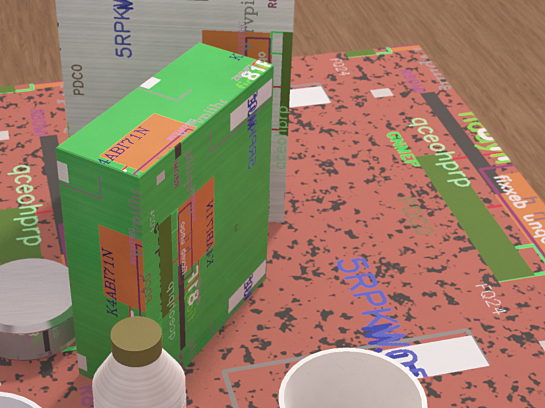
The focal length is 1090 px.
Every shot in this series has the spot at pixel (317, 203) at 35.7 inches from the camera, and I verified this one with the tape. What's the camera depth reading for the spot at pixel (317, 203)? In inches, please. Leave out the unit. 35.7
